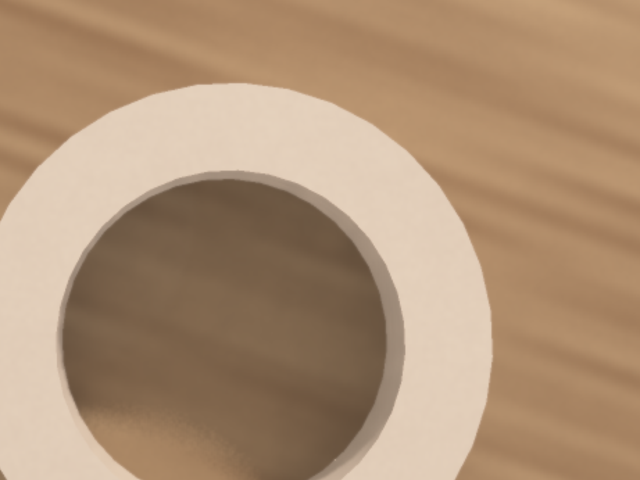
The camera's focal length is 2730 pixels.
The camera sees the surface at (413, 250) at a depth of 0.25 metres.
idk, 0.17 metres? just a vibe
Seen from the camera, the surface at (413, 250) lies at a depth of 0.25 metres.
